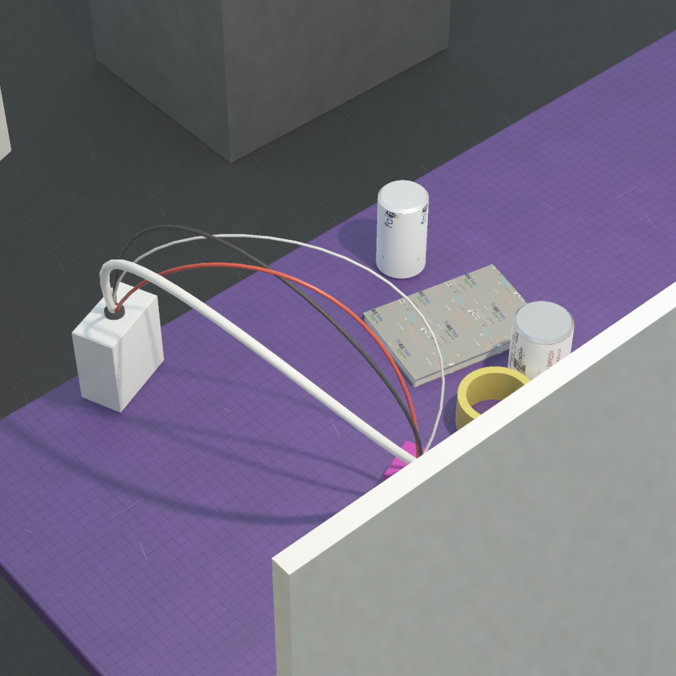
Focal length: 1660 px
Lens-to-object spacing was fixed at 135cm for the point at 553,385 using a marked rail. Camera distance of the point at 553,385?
135cm.
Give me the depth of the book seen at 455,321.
214cm.
